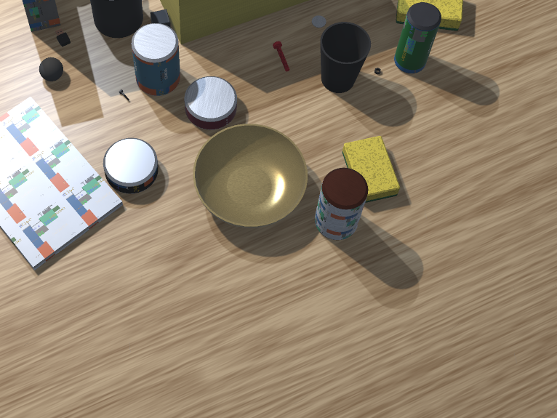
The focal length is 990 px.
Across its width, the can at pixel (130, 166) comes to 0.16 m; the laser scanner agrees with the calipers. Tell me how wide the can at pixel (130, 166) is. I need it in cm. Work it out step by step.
Physical span = 16.0 cm (from the question)
So the width is 16.0 cm.
